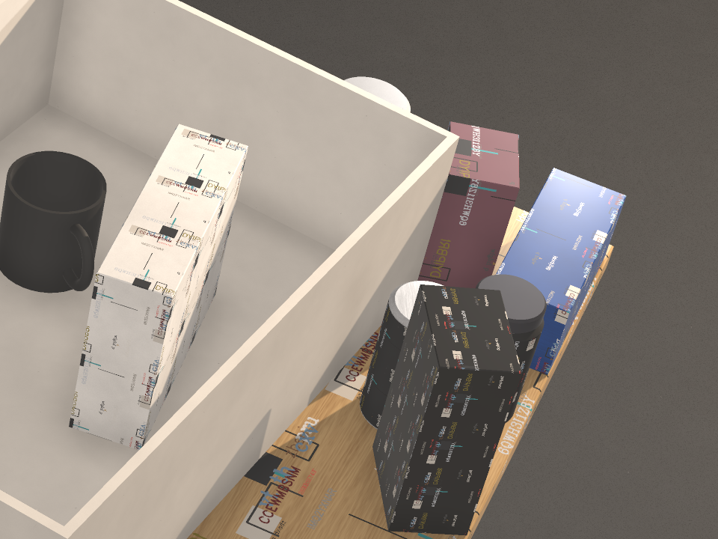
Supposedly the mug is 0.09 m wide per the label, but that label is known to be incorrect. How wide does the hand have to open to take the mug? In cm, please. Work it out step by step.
Depth ≈ 198.0 cm
Opposite edges: (2, 215), (99, 229)
Apparent span = sqrt((99 - 2)^2 + (229 - 215)^2) = 98 px
Focal length ≈ 2360 px
True span = depth * apparent span / focal length = 198.0 * 98 / 2360 = 8.2 cm
